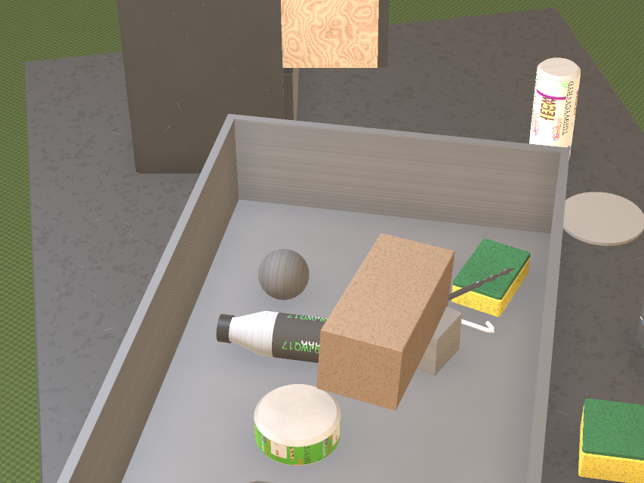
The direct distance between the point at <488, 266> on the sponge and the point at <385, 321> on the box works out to 0.26 m.
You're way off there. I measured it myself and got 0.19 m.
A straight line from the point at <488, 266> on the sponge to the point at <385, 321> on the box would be 0.19 m long.
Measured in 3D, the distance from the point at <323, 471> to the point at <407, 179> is 0.31 m.
